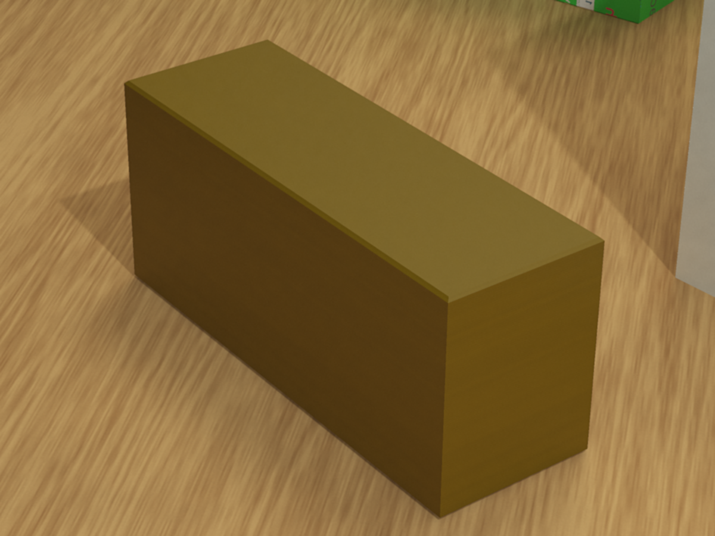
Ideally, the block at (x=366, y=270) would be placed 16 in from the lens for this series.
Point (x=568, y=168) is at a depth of 24.7 in.
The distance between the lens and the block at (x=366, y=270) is 18.5 in.
